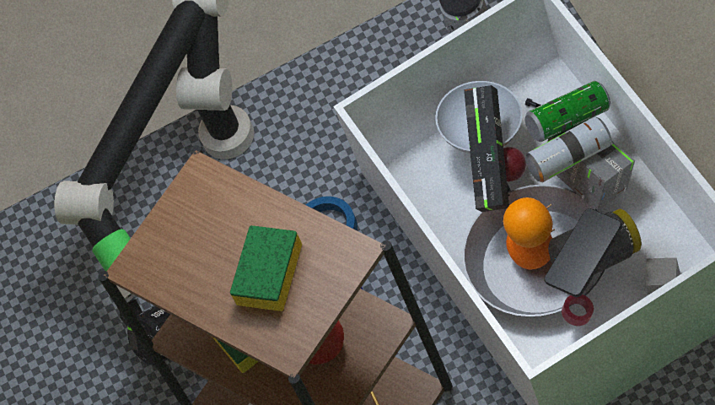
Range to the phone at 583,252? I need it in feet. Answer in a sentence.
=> It's 13.5 feet away.
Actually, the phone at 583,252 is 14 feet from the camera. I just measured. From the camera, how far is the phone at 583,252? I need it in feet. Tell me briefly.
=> 14 feet from the camera.
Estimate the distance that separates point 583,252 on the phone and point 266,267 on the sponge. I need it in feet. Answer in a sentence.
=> It comes to 2 feet.
